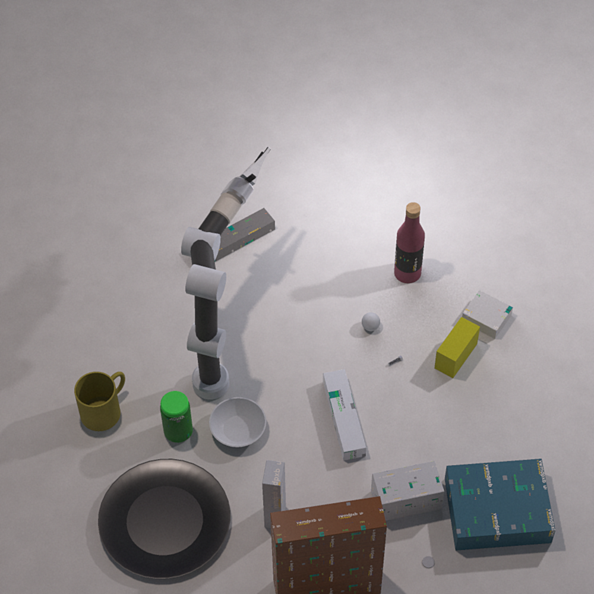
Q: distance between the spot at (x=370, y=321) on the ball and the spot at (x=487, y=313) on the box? About 0.25m apart.
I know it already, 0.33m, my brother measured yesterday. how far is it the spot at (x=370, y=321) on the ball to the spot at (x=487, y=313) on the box 0.33m
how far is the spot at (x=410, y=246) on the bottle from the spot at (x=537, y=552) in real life It comes to 0.91m.
